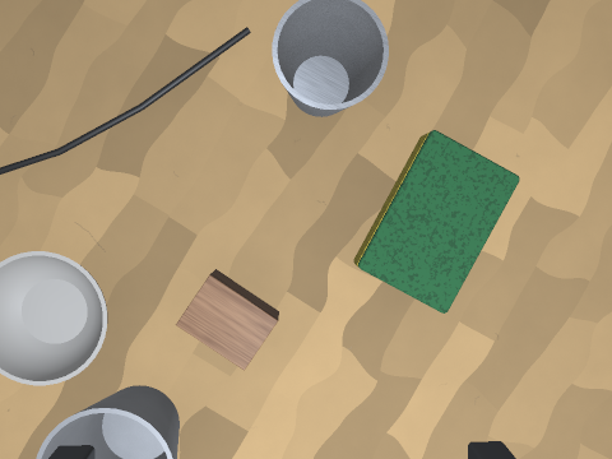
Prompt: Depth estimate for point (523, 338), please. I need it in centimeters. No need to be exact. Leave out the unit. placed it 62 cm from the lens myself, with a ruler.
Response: 62

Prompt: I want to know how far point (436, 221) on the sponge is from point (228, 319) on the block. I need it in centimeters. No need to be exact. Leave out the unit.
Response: 21

